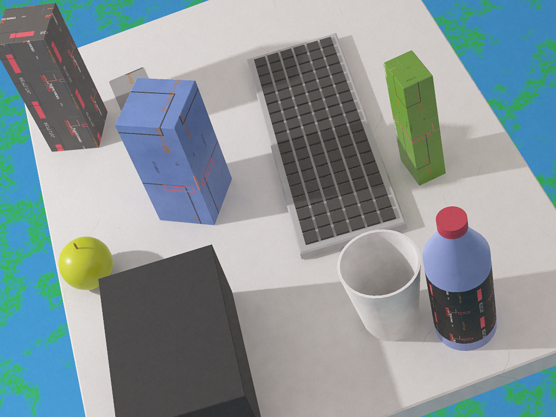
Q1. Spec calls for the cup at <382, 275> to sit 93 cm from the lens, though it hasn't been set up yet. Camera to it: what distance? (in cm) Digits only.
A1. 117

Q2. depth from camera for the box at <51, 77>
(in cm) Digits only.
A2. 134

